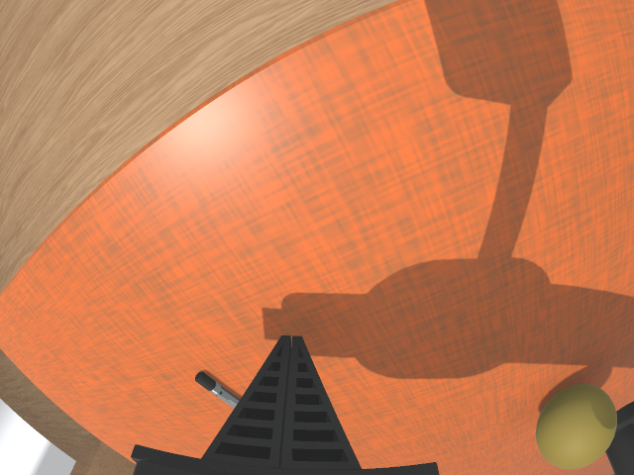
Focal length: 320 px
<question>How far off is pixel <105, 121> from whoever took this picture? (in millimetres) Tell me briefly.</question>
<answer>About 772 mm.</answer>
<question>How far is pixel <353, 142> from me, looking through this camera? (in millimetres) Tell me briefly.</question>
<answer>Depth: 108 mm.</answer>
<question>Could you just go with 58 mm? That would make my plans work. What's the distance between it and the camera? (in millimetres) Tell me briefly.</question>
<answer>About 108 mm.</answer>
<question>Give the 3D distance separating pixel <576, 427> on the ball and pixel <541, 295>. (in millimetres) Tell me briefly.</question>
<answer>~108 mm</answer>
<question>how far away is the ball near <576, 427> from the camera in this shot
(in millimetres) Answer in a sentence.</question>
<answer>It's about 135 mm away.</answer>
